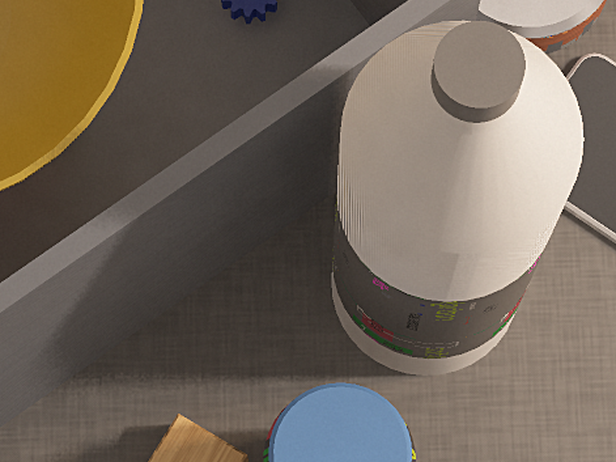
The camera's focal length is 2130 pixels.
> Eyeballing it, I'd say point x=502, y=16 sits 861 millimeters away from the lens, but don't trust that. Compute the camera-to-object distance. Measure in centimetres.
about 99.5 cm
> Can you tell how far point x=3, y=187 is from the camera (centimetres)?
about 82.4 cm
